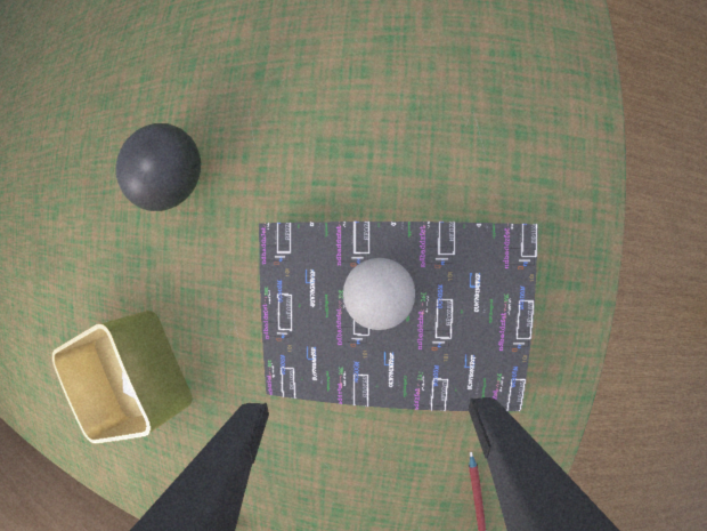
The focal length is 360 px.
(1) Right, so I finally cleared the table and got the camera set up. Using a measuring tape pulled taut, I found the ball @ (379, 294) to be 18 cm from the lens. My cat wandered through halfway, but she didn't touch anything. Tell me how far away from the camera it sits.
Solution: 18 cm
